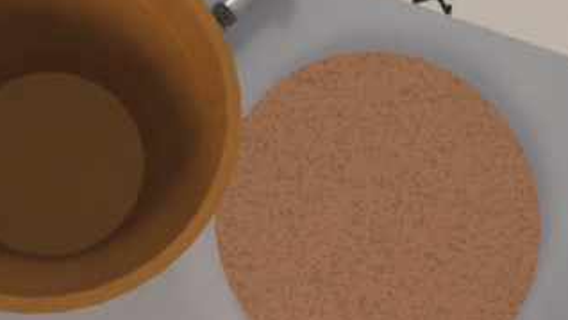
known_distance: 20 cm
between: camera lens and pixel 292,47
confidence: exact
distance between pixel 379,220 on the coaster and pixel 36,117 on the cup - 7.1 cm
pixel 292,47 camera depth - 20 cm
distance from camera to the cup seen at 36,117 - 18.4 cm
